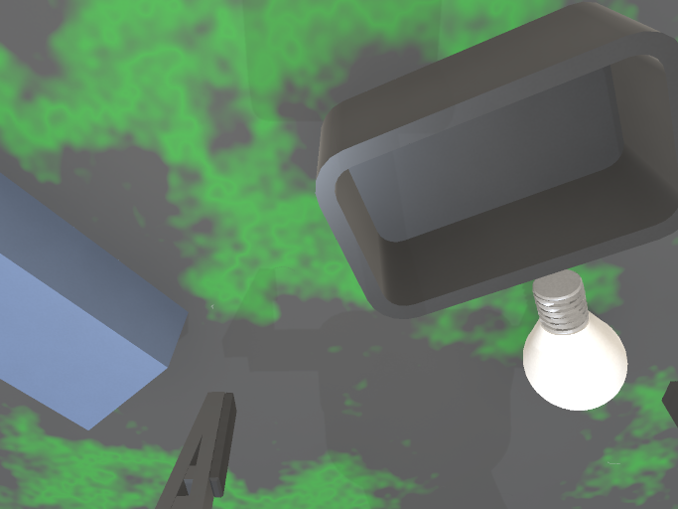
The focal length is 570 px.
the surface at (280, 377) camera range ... 24.7 cm
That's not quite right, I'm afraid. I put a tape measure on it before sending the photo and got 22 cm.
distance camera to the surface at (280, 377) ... 22 cm
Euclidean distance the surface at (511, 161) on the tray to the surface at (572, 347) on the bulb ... 6.1 cm
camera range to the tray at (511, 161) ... 16.7 cm
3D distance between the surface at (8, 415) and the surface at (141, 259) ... 10.3 cm
